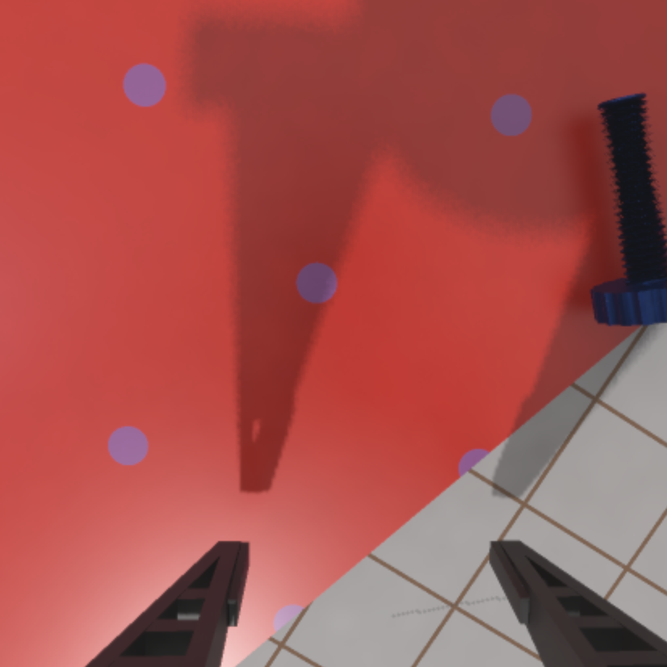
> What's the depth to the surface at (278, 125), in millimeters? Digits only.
121
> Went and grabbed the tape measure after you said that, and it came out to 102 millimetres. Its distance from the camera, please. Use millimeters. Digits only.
102
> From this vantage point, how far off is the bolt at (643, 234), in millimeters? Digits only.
95
